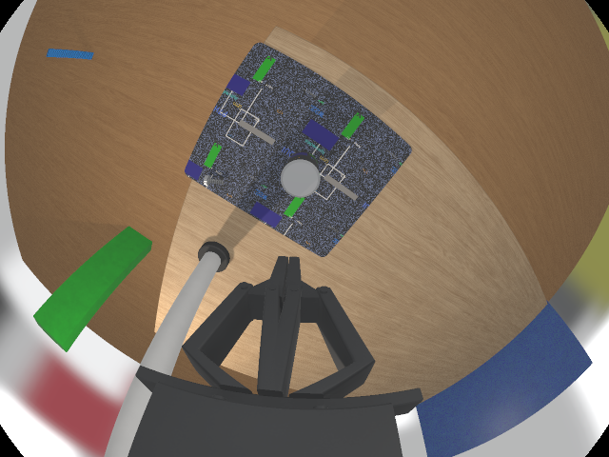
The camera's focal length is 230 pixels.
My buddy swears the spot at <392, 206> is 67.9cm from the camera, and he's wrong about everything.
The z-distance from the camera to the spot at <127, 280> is 182.7cm.
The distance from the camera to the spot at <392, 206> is 51.2cm.
